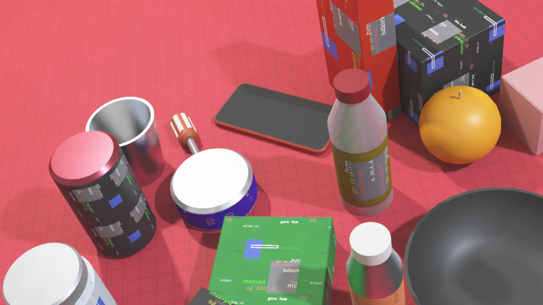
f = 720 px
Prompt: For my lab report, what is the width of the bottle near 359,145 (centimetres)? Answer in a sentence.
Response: The true width of the bottle near 359,145 is 5 centimetres.

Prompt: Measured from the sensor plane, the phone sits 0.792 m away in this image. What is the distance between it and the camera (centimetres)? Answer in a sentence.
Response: The scene depth at the phone is 79.2 centimetres.

